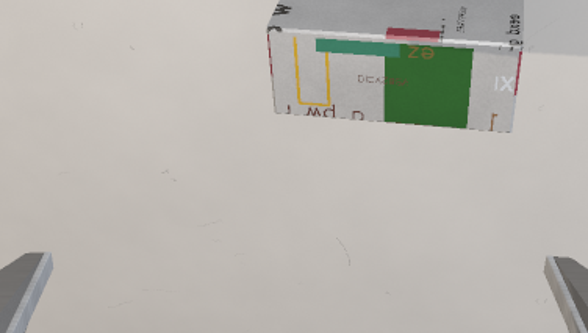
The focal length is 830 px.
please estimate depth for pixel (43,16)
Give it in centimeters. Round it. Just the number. 33
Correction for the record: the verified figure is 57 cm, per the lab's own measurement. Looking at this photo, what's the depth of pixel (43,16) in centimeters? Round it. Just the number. 57
